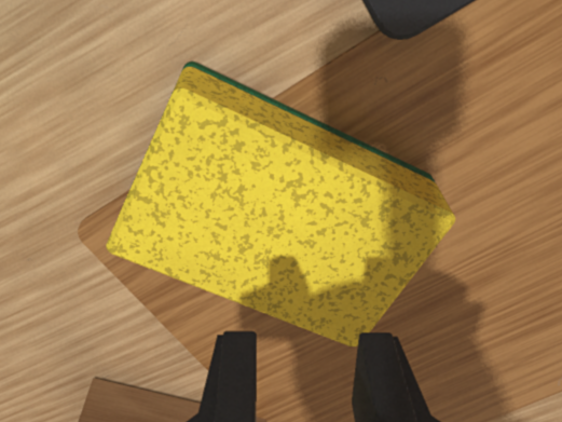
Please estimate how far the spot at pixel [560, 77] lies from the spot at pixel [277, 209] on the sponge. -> I get 11.3 cm.
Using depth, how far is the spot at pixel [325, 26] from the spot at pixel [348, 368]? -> Around 16.3 cm.
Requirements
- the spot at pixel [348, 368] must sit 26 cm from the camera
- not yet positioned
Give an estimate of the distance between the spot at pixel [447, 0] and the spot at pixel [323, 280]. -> That's roughly 10.4 cm.
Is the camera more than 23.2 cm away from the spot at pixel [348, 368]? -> Yes
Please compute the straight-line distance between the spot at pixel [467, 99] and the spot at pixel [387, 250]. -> I get 6.3 cm.
